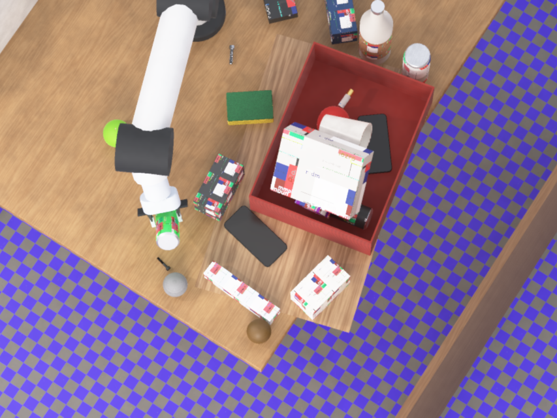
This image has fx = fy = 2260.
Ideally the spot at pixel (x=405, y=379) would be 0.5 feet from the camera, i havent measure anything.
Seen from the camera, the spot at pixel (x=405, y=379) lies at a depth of 19.5 feet.
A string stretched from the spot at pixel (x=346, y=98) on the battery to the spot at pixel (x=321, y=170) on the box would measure 0.8 feet.
